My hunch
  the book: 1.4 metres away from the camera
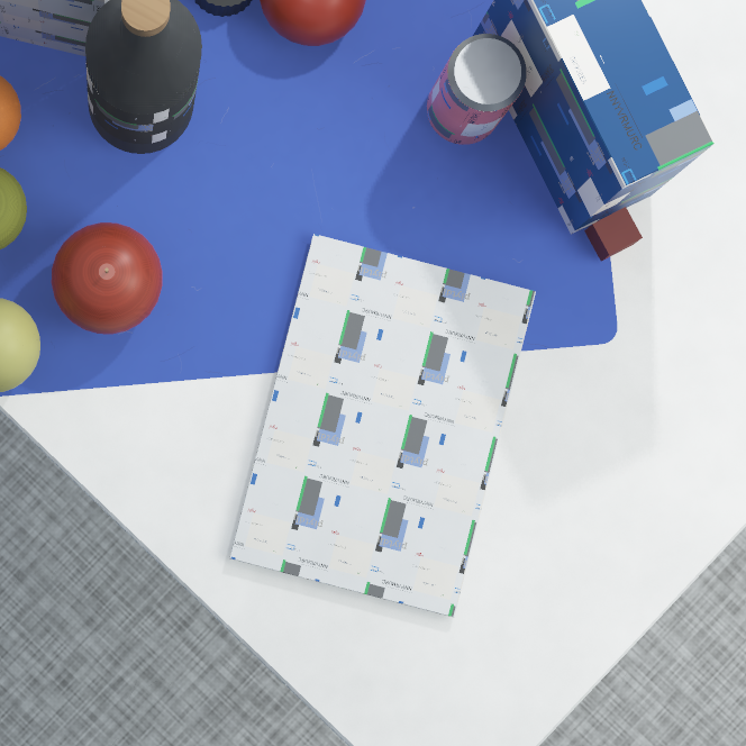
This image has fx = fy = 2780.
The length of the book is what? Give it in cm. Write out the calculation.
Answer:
Depth ≈ 196.4 cm
Opposite edges: (341, 587), (425, 263)
Span in pixels = √((425 - 341)² + (587 - 263)²) = 335 px
Physical span = depth × span in pixels / focal length = 196.4 × 335 / 2780 = 23.7 cm
